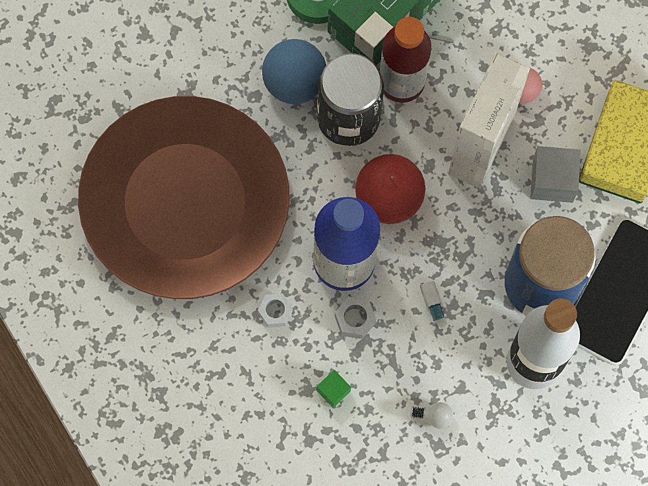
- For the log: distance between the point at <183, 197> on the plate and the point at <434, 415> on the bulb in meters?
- Somewhere around 0.36 meters.
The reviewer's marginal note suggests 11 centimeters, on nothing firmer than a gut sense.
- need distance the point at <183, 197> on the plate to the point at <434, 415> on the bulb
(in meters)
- I get 0.36 meters.
